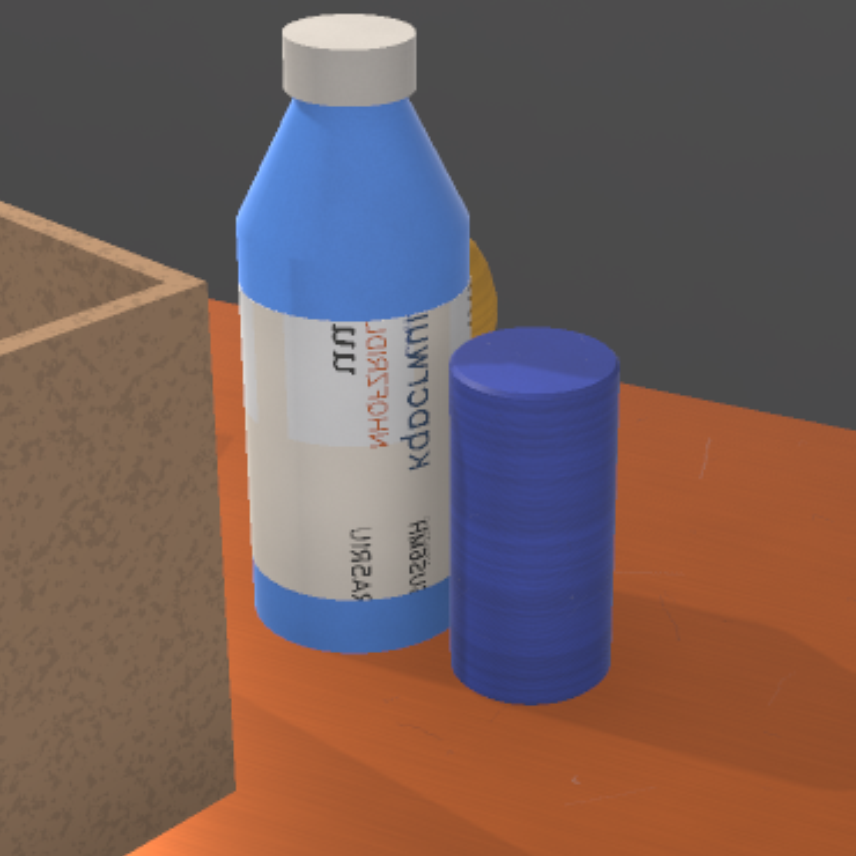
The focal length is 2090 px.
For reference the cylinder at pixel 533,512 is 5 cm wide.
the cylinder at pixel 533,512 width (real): 5 cm
